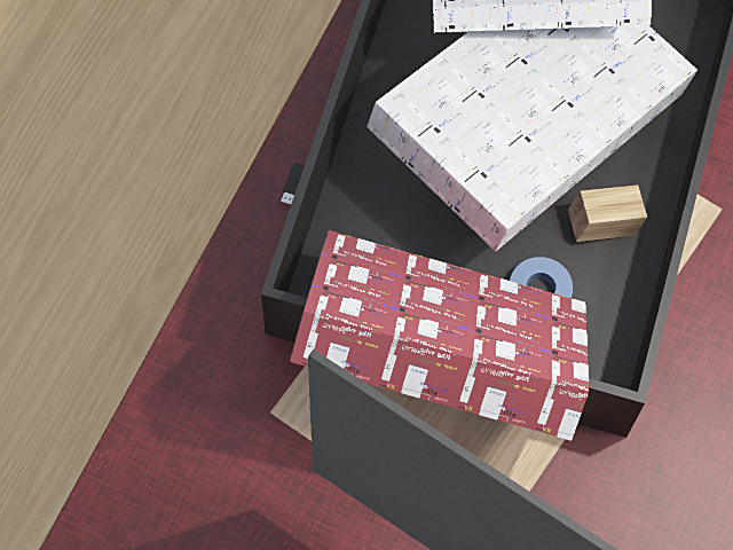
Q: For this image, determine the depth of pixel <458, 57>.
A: Approximately 6.3 ft
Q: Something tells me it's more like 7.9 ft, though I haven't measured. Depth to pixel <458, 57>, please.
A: Approximately 6.3 ft
